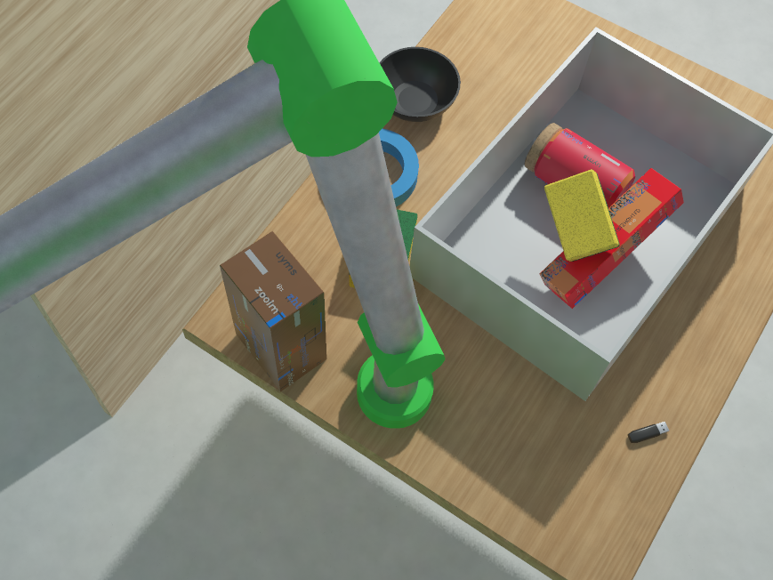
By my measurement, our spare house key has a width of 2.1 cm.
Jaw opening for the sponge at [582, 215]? 6.2 cm.
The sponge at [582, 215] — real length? 9.5 cm.
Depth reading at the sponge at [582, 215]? 115 cm.
